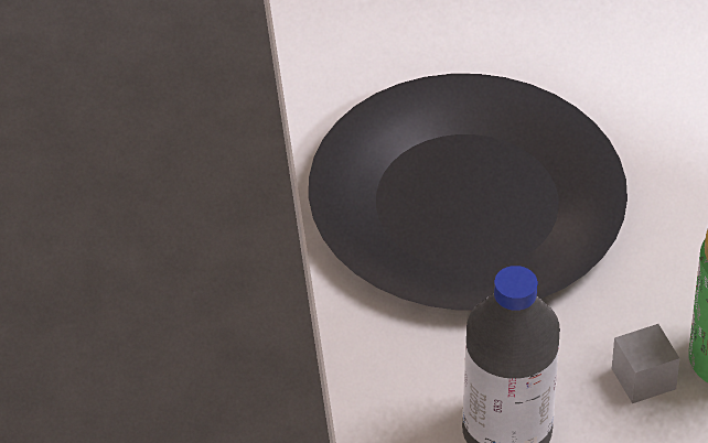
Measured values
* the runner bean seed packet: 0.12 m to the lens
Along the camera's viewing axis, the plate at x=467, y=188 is 2.87 m out.
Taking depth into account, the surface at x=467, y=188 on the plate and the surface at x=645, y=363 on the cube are 0.24 m apart.
